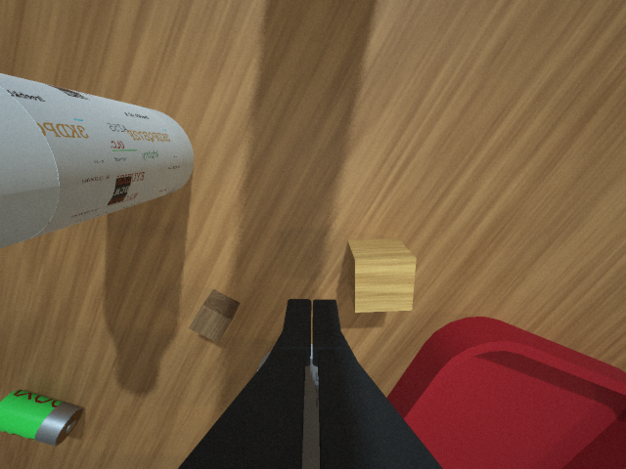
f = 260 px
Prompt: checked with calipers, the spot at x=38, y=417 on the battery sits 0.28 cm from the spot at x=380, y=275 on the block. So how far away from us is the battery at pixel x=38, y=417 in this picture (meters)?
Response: 0.202 m

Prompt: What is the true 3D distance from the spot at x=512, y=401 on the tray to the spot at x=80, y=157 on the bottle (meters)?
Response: 0.318 m

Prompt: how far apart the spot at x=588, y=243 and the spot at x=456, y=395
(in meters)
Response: 0.148 m

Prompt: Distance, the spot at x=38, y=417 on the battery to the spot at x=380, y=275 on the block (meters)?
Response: 0.28 cm can't be right. It looks like about 0.28 m.

